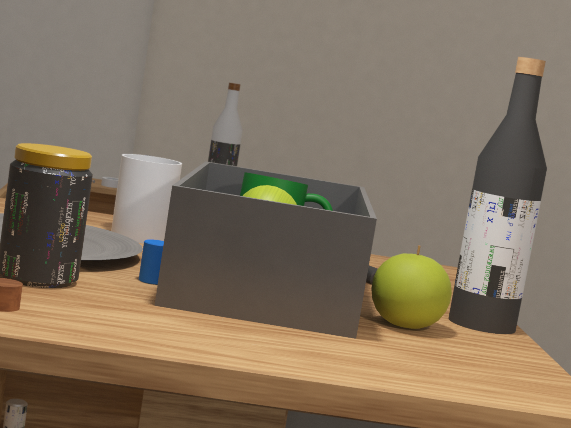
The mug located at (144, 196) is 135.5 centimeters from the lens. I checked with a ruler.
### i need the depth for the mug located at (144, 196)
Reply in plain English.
I'll go with the given 135.5 centimeters.

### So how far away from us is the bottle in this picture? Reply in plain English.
The camera is 114.5 centimeters from the bottle.

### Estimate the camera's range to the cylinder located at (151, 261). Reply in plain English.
The depth is 112.9 centimeters.

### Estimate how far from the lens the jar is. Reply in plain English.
The depth is 102.2 centimeters.

